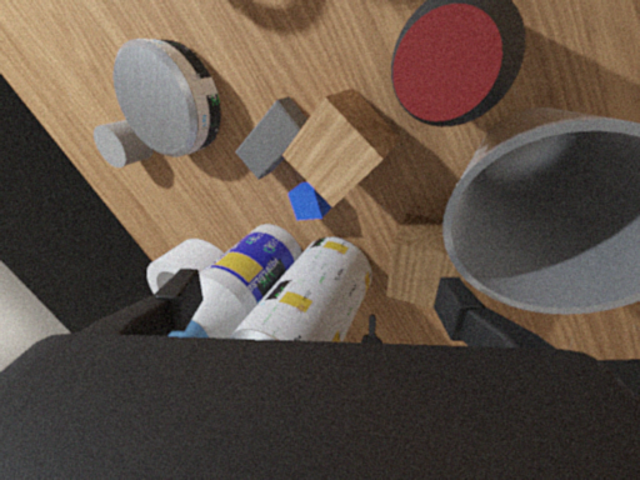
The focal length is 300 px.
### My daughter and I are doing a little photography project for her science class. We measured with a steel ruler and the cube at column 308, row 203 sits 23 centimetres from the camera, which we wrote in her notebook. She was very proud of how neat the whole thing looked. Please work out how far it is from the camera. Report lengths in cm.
23 centimetres

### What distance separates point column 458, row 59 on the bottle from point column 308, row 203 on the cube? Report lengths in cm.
15.4 centimetres

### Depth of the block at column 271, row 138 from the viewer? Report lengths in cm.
21.9 centimetres

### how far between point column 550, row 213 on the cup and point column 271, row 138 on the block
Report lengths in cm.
17.9 centimetres

